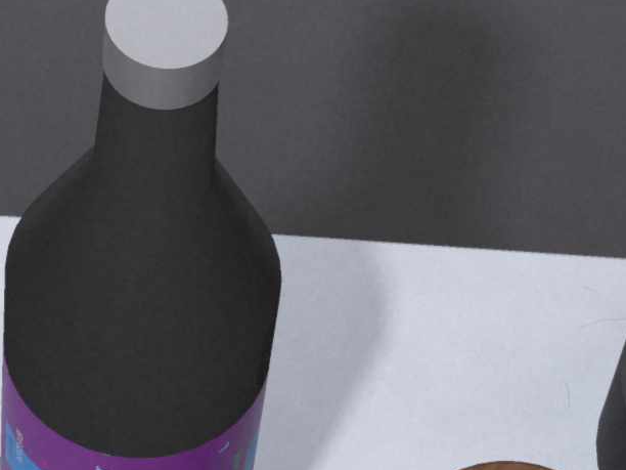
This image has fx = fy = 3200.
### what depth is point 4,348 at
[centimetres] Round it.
~90 cm

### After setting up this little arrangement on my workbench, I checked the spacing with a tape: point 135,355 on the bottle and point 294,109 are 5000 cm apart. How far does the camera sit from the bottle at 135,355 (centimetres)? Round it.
~85 cm

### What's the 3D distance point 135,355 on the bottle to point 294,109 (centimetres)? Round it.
About 66 cm, going by the photo. Is 5000 cm a typo?

